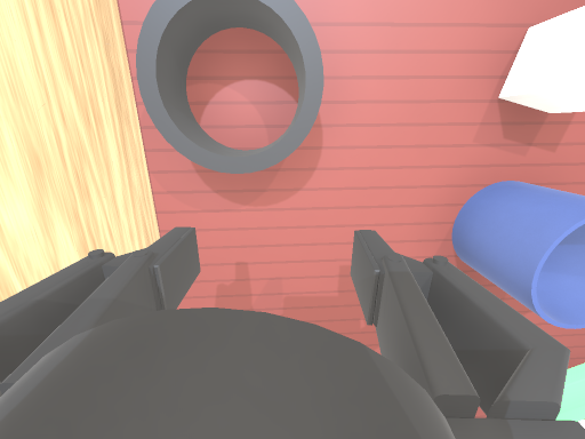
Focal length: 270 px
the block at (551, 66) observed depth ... 15.9 cm.
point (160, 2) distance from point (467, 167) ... 22.3 cm.
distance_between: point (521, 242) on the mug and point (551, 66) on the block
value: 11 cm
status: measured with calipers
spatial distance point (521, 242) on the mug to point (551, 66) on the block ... 11 cm.
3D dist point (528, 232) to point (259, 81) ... 20.3 cm.
